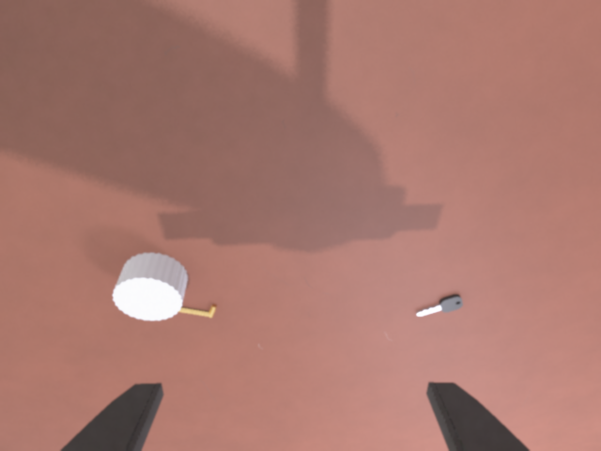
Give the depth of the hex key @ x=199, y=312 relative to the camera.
11.4 inches
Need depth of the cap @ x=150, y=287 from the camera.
9.3 inches
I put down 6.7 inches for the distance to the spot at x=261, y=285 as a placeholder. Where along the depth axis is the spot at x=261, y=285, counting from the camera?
11 inches
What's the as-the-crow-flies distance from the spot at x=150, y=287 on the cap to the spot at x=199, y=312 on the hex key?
2.5 inches
